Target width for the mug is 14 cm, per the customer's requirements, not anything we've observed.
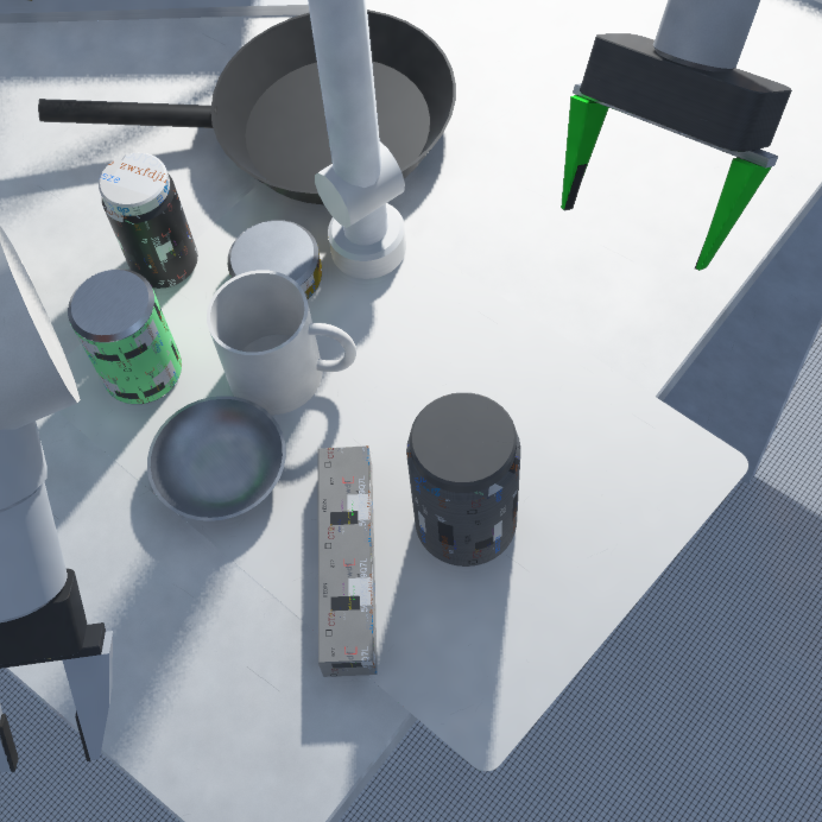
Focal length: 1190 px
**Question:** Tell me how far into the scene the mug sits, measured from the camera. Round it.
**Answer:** 107 cm

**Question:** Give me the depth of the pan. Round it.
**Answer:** 121 cm

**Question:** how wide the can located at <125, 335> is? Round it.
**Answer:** 7 cm

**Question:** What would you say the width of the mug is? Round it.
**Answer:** 12 cm

